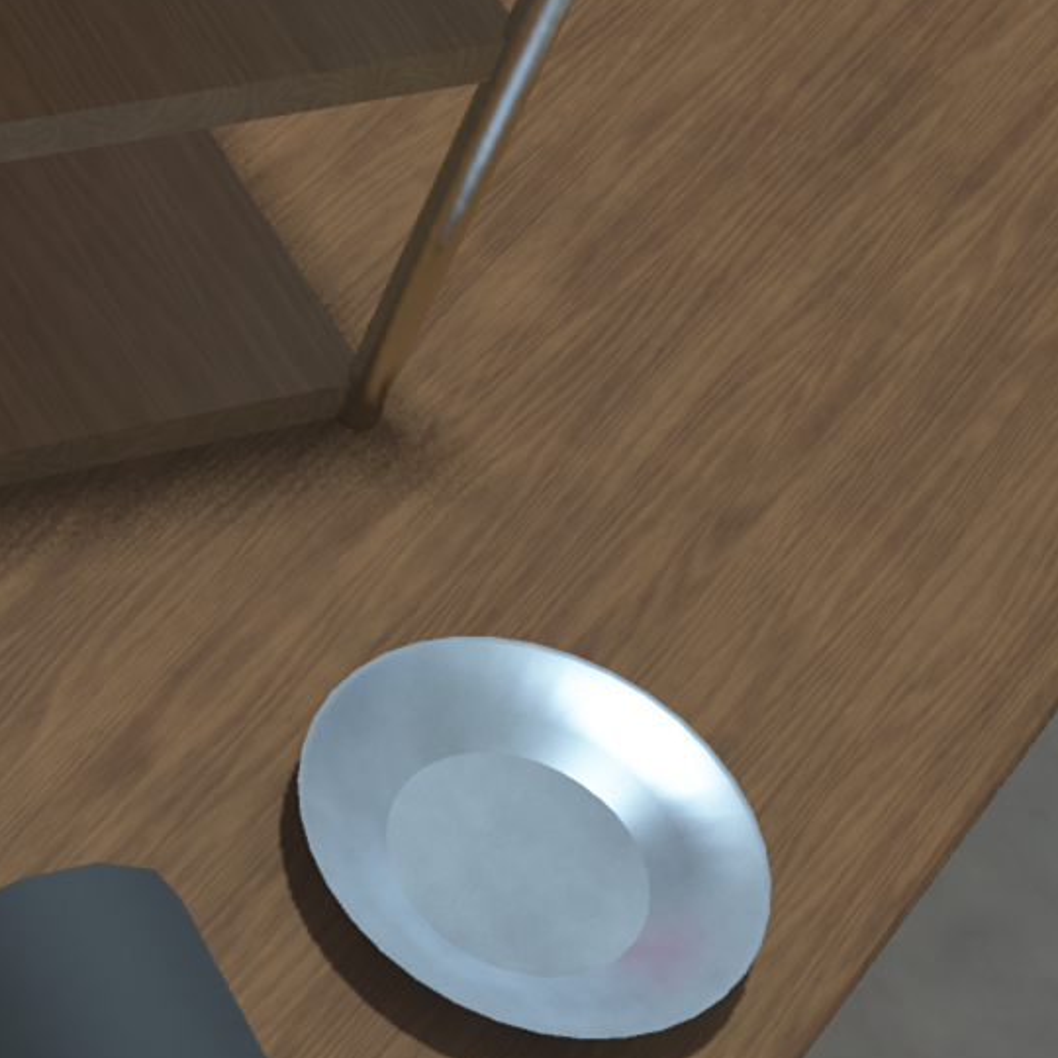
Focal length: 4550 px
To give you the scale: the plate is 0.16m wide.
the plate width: 0.16m
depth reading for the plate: 1.49m
